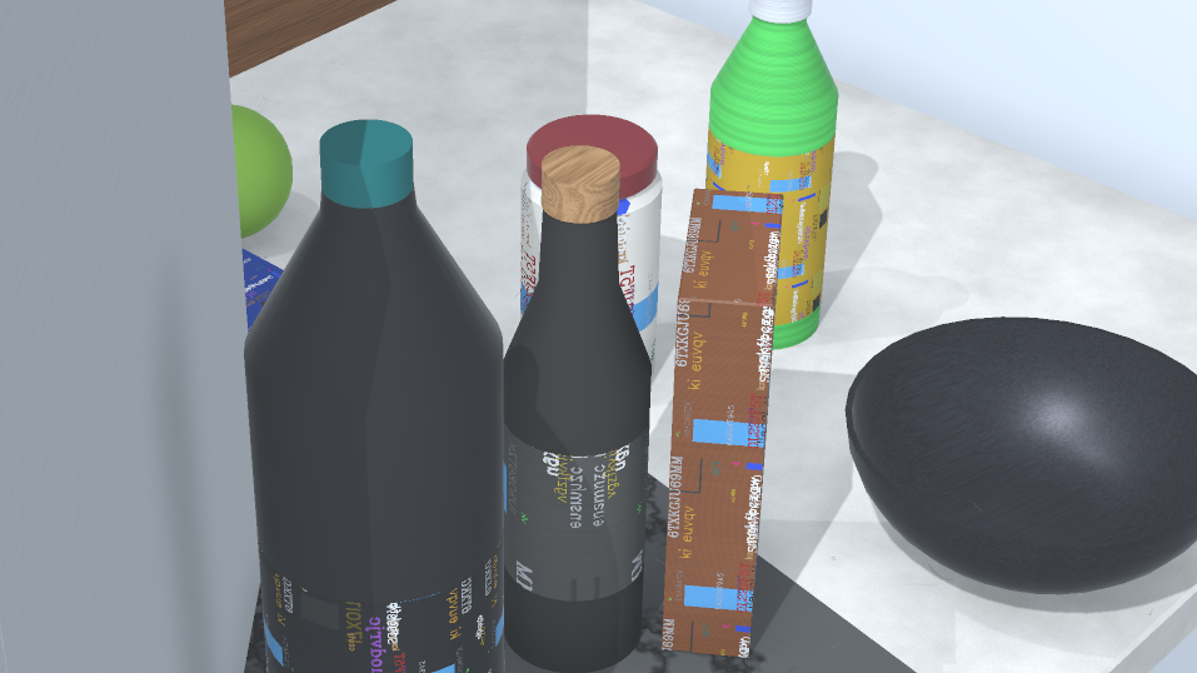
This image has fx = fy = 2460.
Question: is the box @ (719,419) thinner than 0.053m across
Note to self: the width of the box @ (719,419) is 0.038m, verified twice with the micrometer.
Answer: Yes.

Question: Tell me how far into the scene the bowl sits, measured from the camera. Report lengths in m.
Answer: The bowl is at a depth of 1.162m.

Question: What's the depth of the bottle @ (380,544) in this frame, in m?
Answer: In camera coordinates, the bottle @ (380,544) has a depth of 0.831m.

